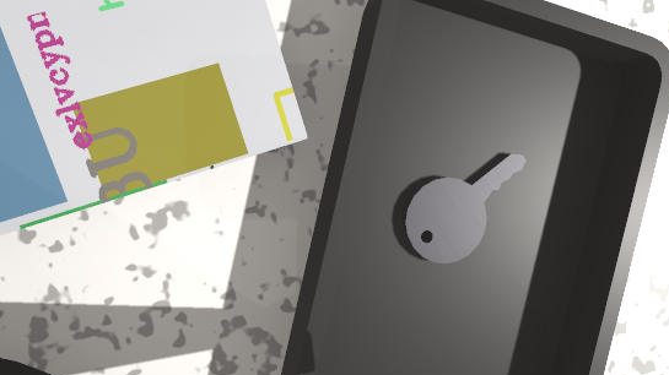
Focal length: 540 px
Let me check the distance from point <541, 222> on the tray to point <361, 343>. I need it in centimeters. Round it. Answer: Approx. 7 centimeters
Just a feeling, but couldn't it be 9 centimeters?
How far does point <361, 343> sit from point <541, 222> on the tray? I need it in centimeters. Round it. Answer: Approx. 7 centimeters
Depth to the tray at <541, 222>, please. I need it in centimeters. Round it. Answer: Approx. 18 centimeters
